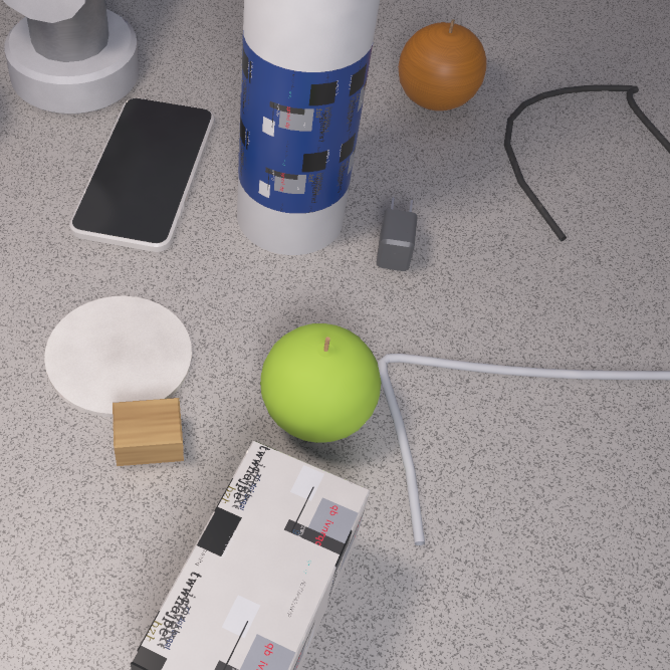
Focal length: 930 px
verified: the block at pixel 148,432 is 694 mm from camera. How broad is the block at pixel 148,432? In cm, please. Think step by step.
Depth = 69.4 cm (your figure)
Opposite edges: (113, 434), (181, 429)
Size in pixels = sqrt((181 - 113)^2 + (434 - 429)^2) = 68 px
True size = depth * size in pixels / focal length = 69.4 * 68 / 930 = 5.1 cm
